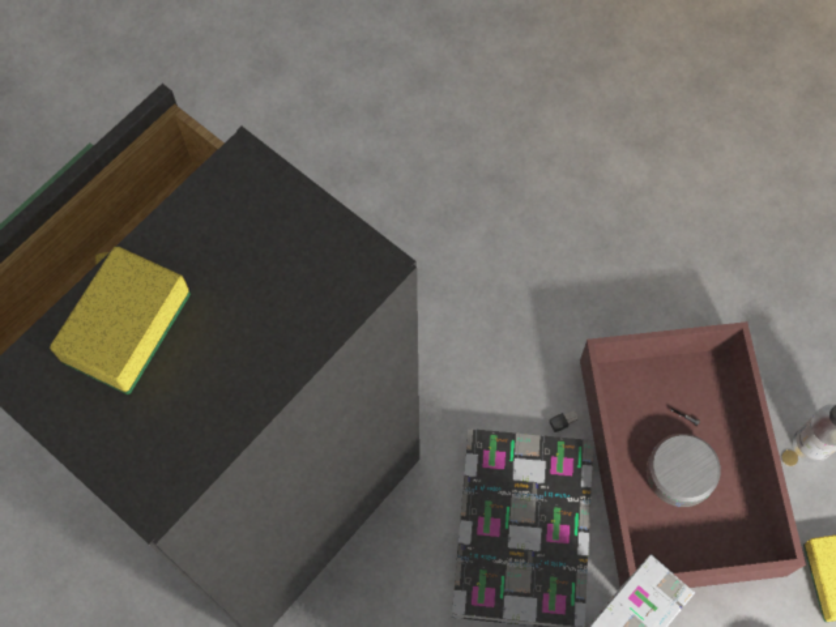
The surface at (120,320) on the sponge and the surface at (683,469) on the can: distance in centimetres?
roughly 78.5 cm
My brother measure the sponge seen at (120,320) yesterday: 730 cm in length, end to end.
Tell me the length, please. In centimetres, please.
It looks closer to 9.7 cm, so I'd double-check that 730 cm.
